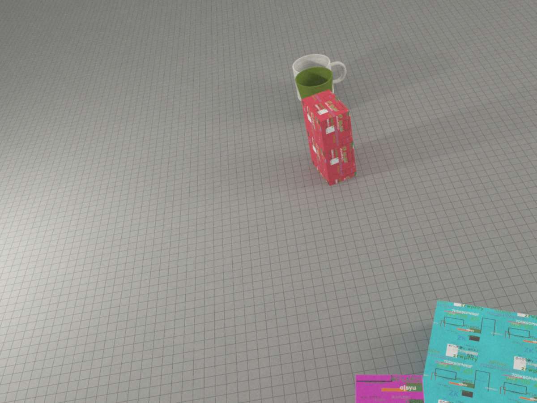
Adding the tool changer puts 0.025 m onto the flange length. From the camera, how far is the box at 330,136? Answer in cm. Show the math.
True size ≈ 18.5 cm
Edges: (322, 91), (338, 182)
Size in the image = √((338 − 322)² + (182 − 91)²) = 92 px
Focal length ≈ 580 px
Depth = focal length × true size / size in the image = 580 × 18.5 / 92 = 116.6 cm
